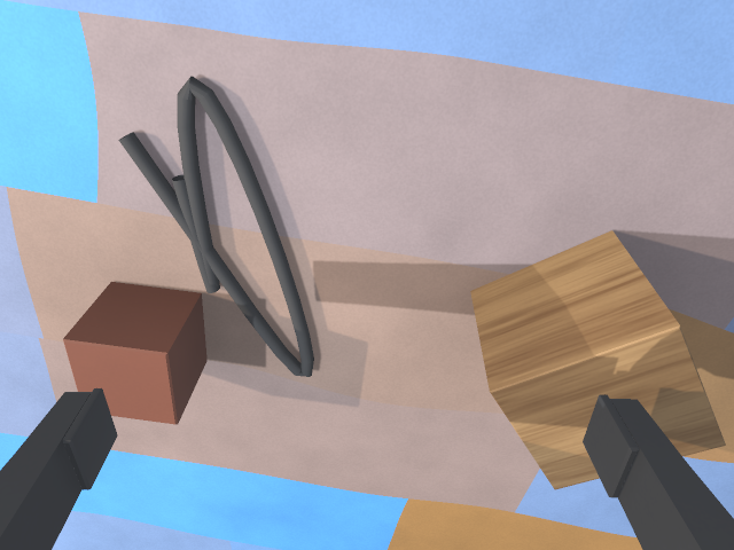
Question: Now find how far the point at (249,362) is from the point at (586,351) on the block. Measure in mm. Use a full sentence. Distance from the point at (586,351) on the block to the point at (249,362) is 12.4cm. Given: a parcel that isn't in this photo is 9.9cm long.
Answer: A string stretched from the point at (586,351) on the block to the point at (249,362) would measure 124 mm.

